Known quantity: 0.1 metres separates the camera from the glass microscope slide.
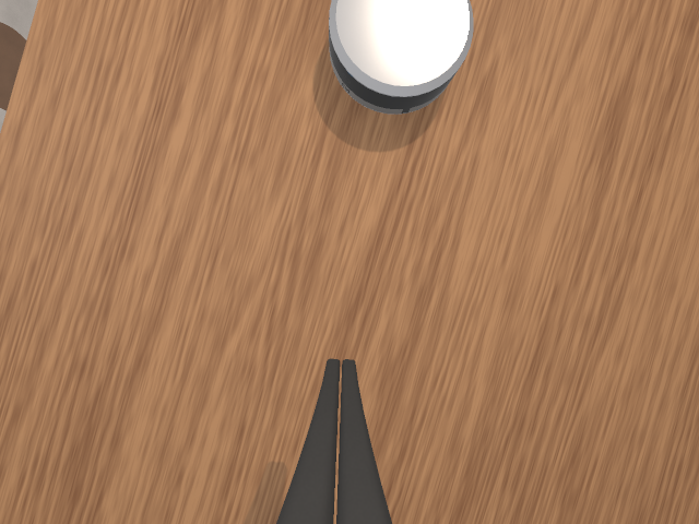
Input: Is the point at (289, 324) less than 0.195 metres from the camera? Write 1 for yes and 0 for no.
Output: 0
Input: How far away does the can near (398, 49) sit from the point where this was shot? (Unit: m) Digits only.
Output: 0.206
